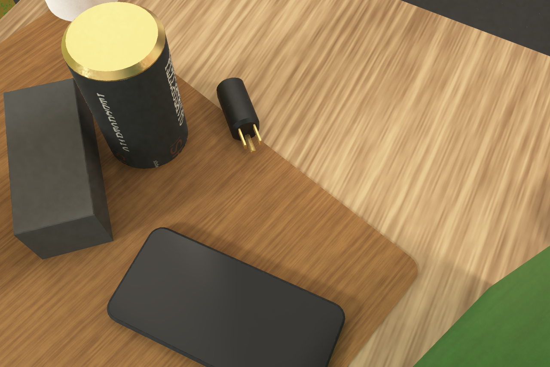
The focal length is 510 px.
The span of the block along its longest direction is 13 centimeters.
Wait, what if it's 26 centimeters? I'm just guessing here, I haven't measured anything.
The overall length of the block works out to 13 centimeters.
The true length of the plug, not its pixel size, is 6.6 centimeters.
